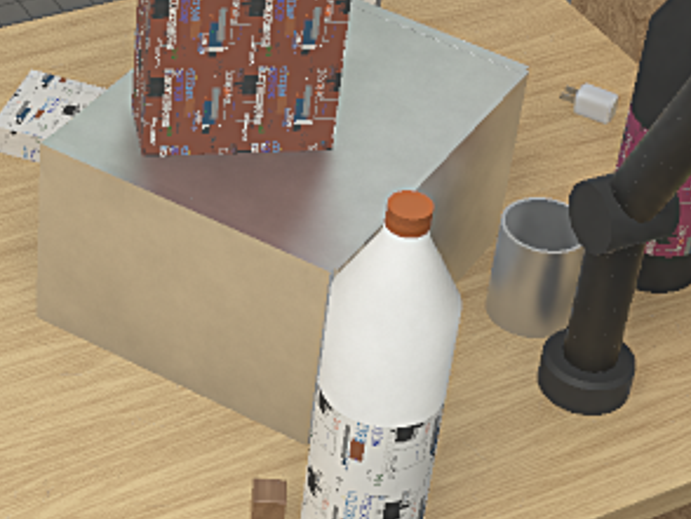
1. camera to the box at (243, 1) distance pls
164 centimetres.
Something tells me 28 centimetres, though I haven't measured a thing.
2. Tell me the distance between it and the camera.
164 centimetres.
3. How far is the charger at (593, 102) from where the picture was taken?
210 centimetres.
